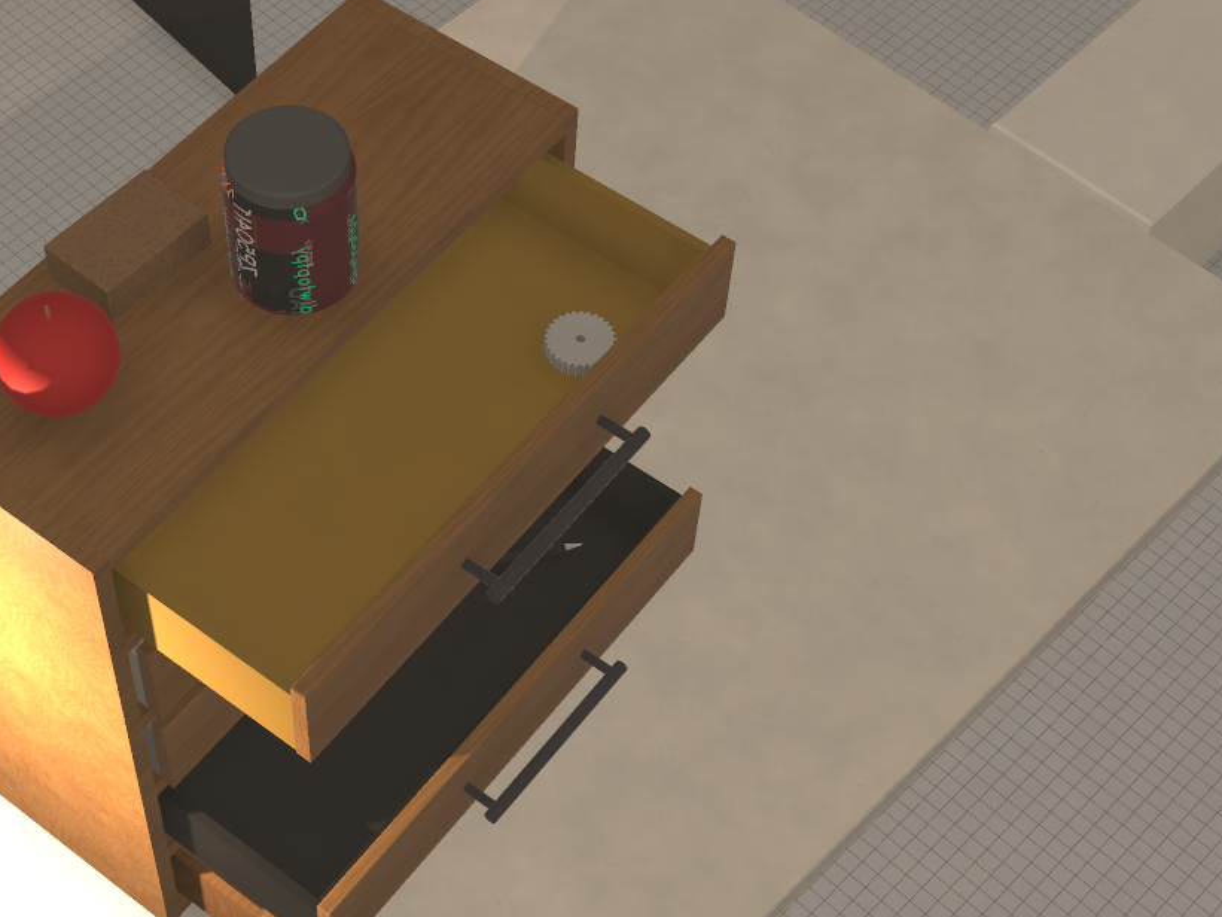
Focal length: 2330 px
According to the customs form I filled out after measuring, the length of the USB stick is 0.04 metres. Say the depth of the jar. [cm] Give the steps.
Physical span: about 13.9 cm
Endpoints: (285, 105), (294, 314)
Span in the image = sqrt((294 - 285)^2 + (314 - 105)^2) = 209 px
Depth = focal length * physical span / span in the image = 2330 * 13.9 / 209 = 155.0 cm
